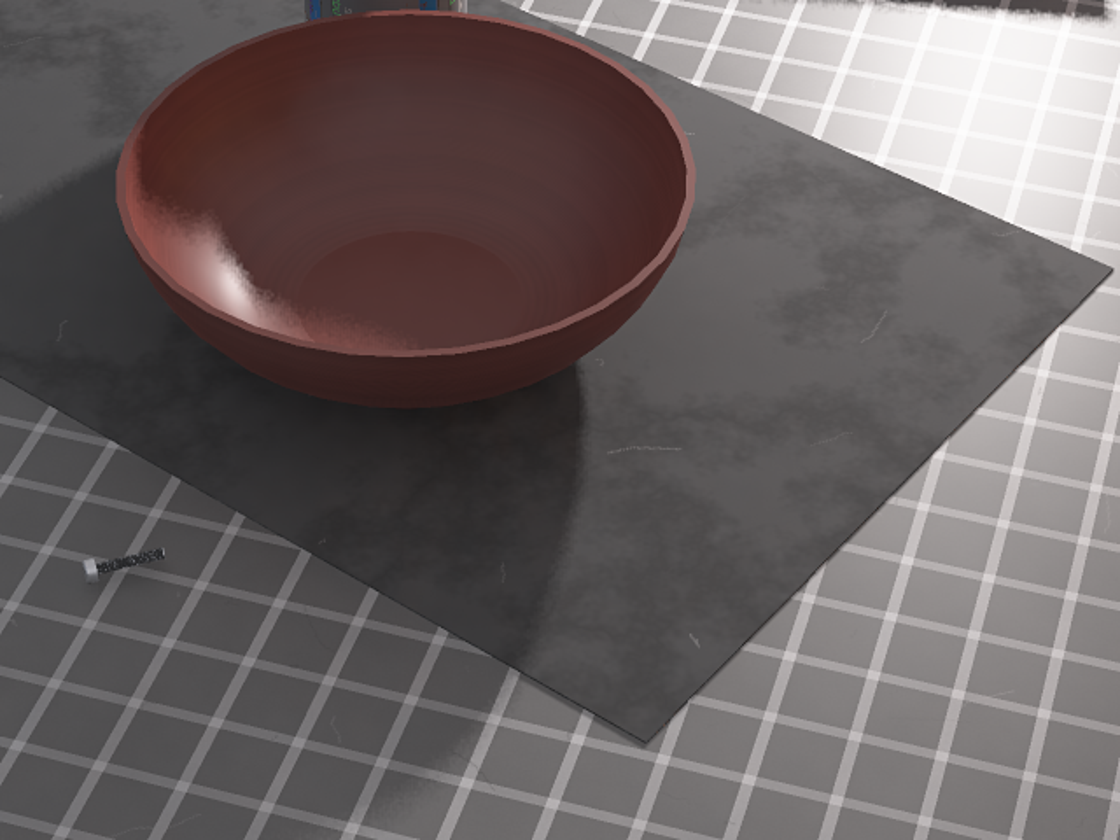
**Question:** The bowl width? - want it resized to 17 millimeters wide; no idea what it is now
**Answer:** 186 millimeters

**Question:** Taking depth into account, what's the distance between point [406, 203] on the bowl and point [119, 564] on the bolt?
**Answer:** 200 millimeters

